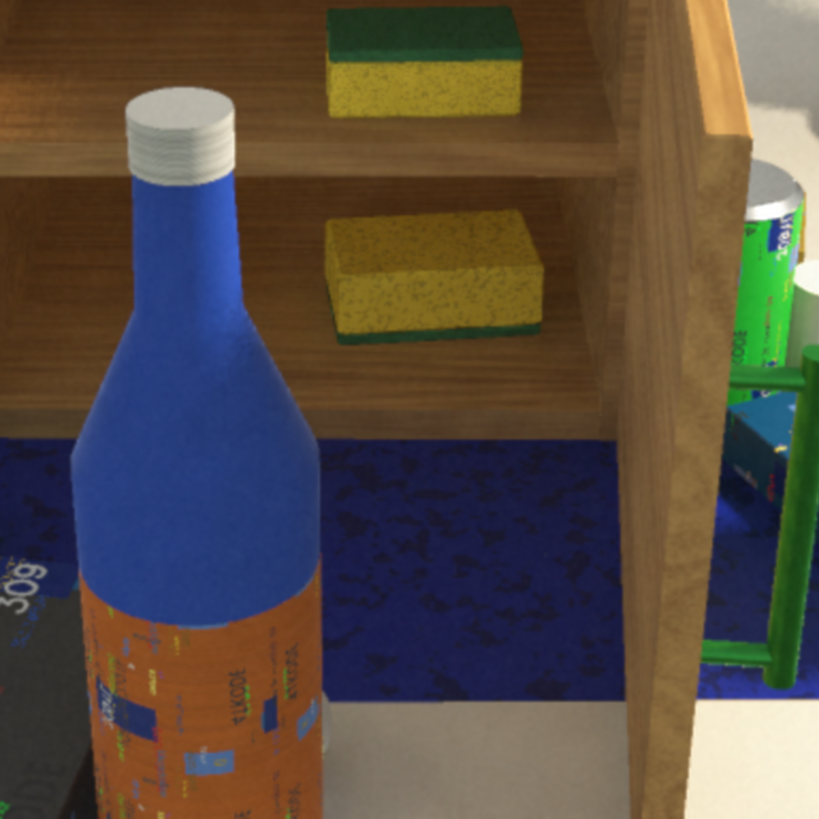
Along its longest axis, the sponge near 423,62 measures 0.09 m.
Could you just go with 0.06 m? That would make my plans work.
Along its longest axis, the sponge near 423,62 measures 0.09 m.
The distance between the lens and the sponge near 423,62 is 0.91 m.
